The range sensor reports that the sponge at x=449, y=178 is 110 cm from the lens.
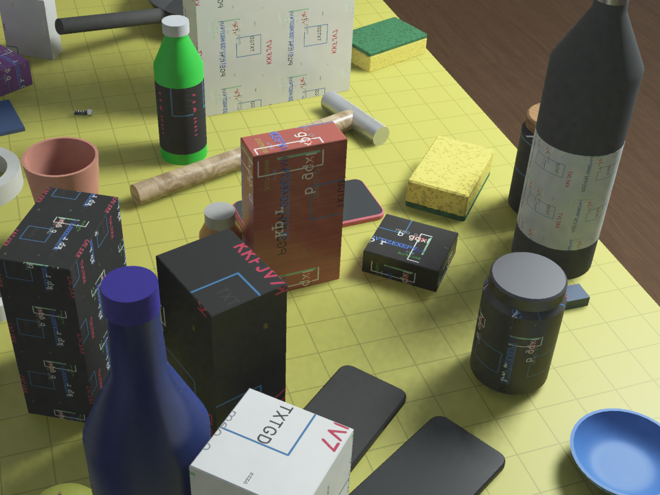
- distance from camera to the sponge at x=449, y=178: 110 cm
